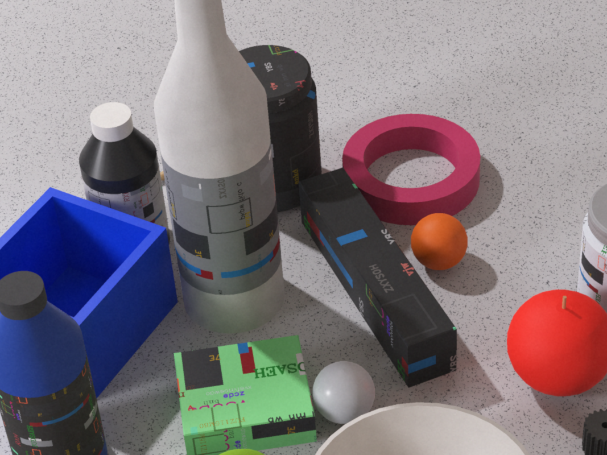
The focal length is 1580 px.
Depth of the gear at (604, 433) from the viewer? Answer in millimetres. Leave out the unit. 1037
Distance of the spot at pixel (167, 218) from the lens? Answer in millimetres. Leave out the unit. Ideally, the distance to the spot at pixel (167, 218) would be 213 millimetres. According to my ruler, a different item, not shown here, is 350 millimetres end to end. 1253
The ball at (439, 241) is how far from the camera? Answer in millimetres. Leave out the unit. 1163
